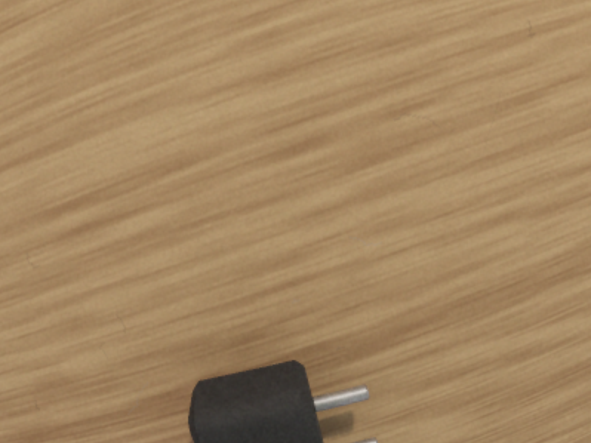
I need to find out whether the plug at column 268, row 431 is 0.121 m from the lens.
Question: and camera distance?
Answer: 0.135 m

